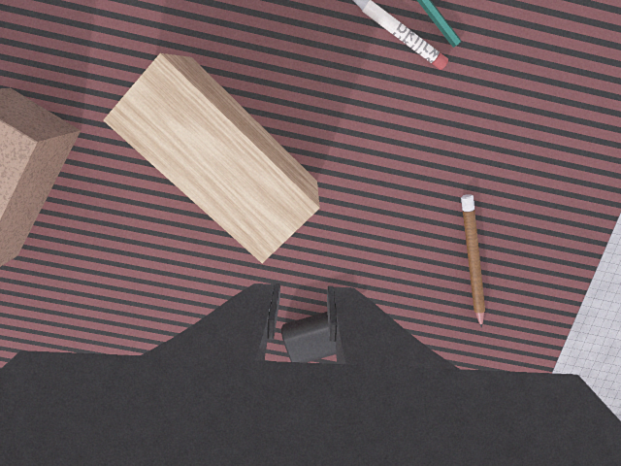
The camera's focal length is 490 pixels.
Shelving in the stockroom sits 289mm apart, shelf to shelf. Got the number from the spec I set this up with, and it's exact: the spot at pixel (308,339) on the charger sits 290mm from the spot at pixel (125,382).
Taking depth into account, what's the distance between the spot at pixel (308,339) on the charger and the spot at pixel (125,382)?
290mm
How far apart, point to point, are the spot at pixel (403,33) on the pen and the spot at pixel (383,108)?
45mm
